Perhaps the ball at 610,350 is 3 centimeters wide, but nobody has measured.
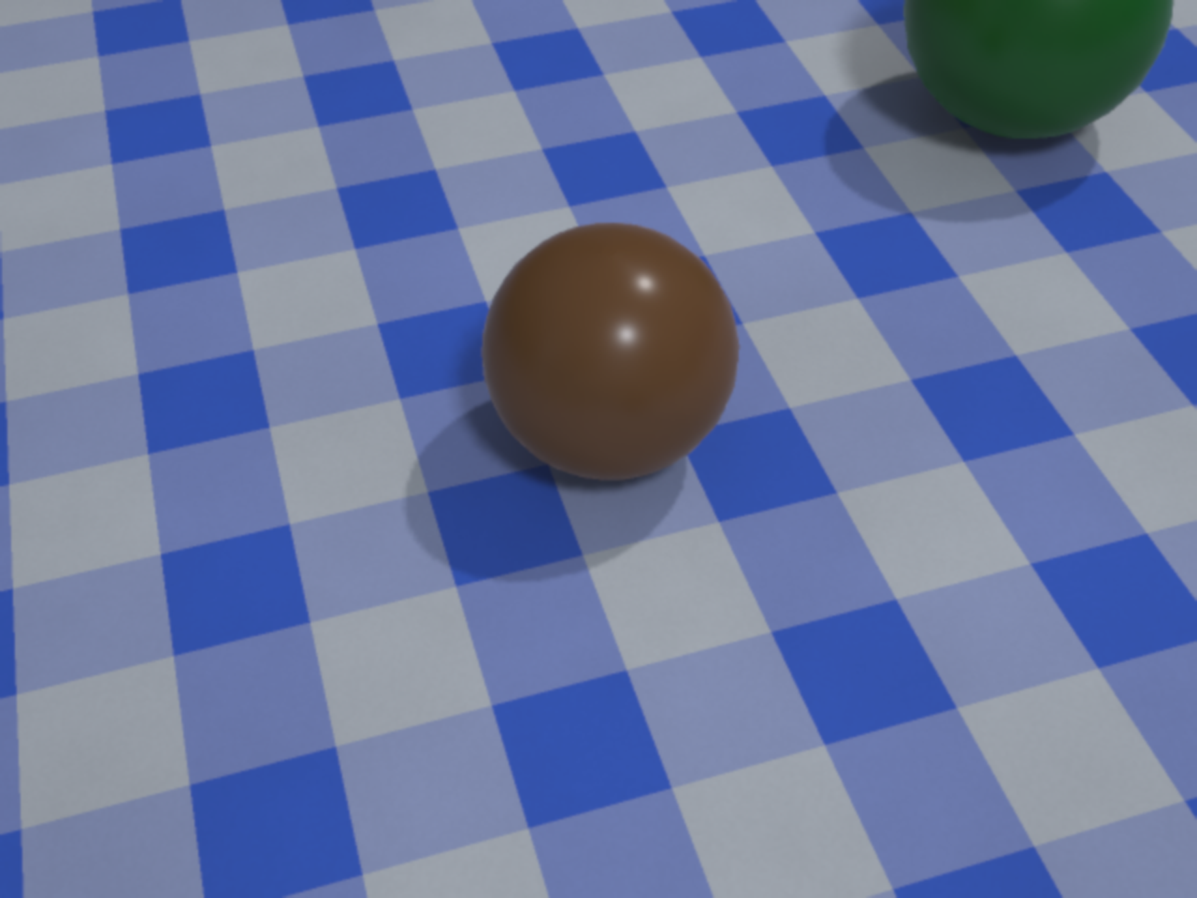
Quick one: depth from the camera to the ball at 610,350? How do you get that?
Real size ≈ 3.8 cm
Edges: (483, 351), (737, 351)
Size in the image = 737 - 483 = 254 px
Focal length ≈ 1460 px
Distance = focal length × real size / size in the image = 1460 × 3.8 / 254 = 21.8 cm
